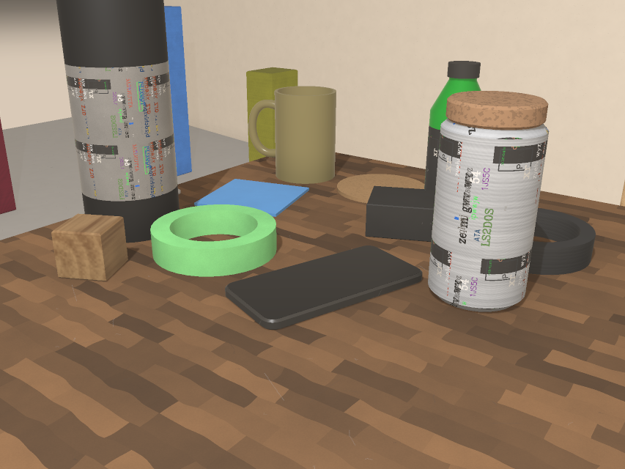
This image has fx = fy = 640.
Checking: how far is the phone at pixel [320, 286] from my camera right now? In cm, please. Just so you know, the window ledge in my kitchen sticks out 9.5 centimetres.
around 47.9 centimetres
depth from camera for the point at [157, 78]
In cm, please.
around 54.5 centimetres
